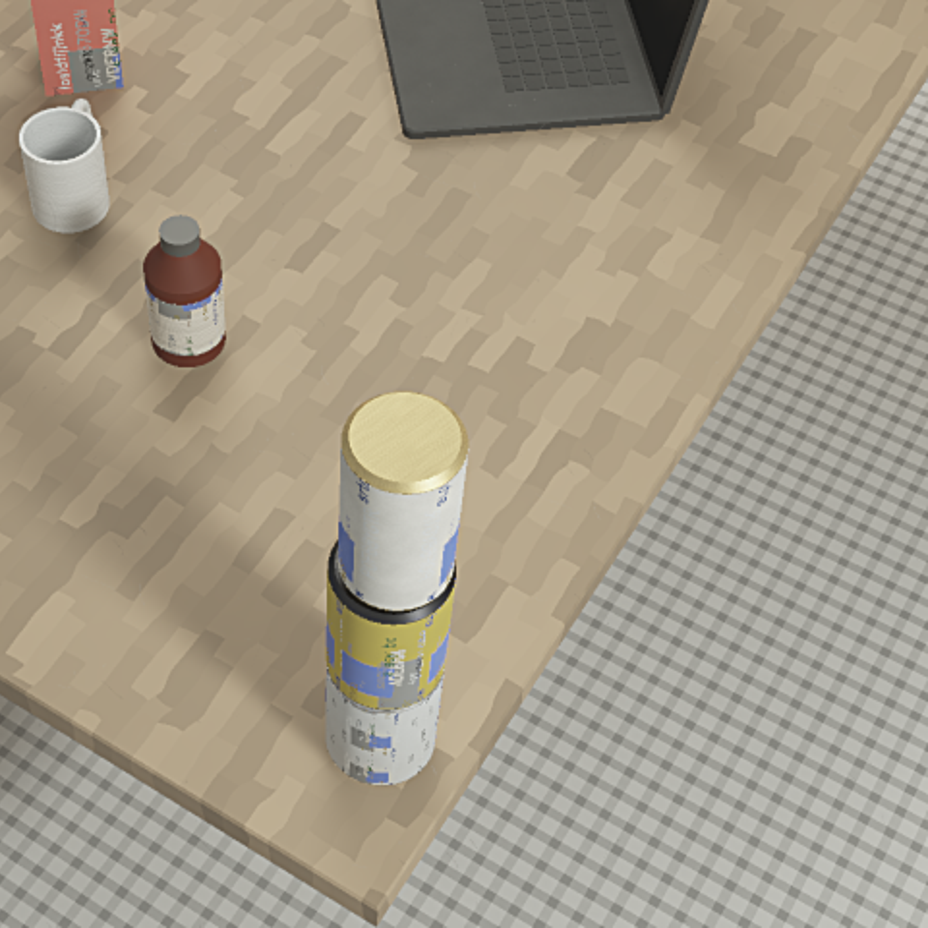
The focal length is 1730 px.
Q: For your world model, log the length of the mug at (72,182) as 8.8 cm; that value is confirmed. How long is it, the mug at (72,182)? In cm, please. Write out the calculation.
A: Actual span = 8.8 cm (your figure)
So the length is 8.8 cm.
